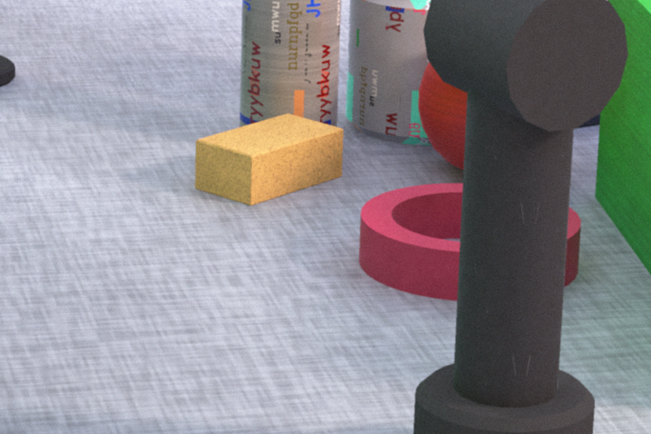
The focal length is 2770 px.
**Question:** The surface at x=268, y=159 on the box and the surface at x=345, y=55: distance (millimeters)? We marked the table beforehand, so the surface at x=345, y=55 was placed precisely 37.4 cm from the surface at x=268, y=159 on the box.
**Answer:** 374 millimeters

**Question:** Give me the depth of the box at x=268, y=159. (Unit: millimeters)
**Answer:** roughly 1785 millimeters

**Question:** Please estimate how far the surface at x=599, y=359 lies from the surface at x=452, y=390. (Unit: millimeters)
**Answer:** roughly 192 millimeters

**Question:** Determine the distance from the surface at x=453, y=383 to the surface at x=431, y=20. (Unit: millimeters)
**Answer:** roughly 183 millimeters

